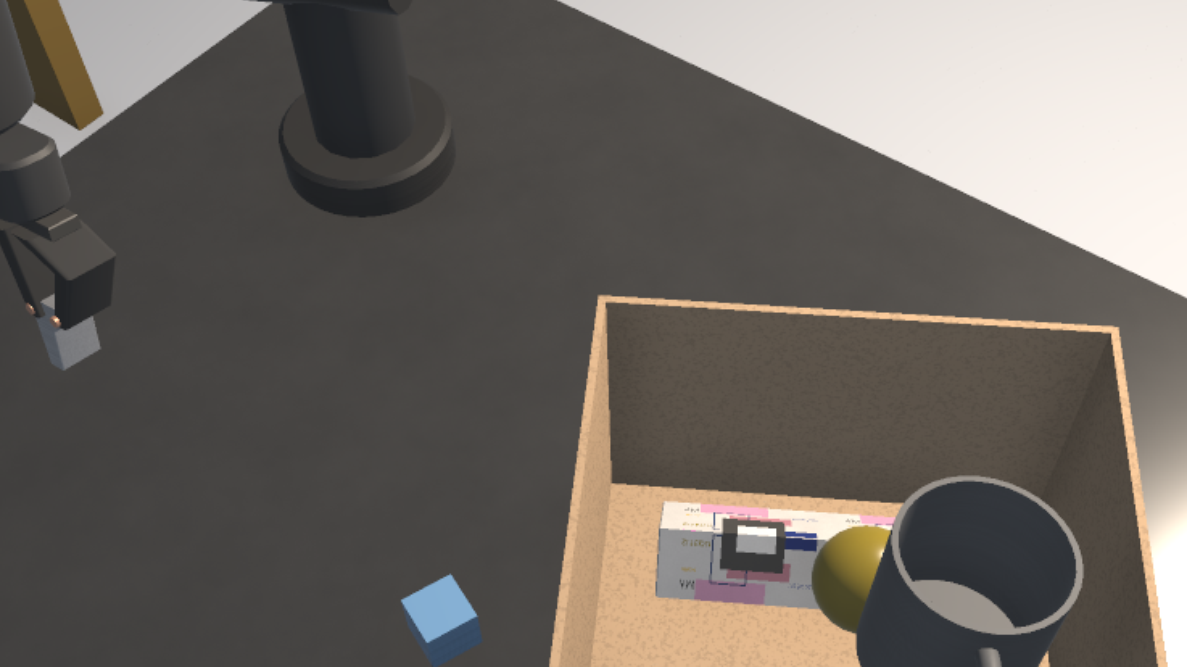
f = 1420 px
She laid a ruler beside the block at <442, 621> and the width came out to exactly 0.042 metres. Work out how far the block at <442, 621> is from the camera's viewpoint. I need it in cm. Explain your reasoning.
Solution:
True size ≈ 4.2 cm (given)
Opposite edges: (413, 636), (469, 606)
Apparent size = √((469 − 413)² + (636 − 606)²) = 64 px
Distance = focal length × true size ÷ apparent size = 1420 × 4.2 ÷ 64 = 93.2 cm
